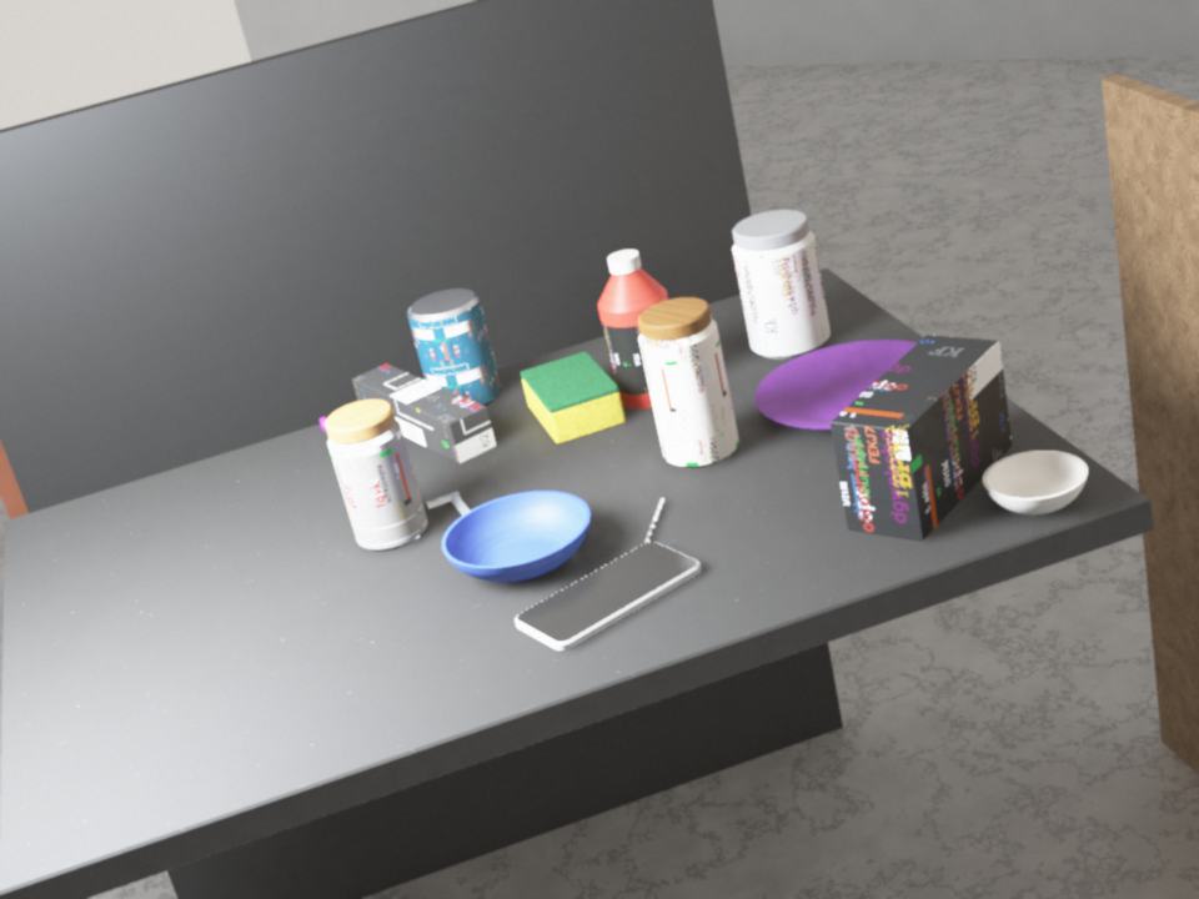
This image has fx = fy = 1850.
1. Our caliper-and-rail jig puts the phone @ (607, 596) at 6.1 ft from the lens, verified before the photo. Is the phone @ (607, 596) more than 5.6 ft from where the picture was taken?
yes
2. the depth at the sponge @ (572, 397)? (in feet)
7.3 ft
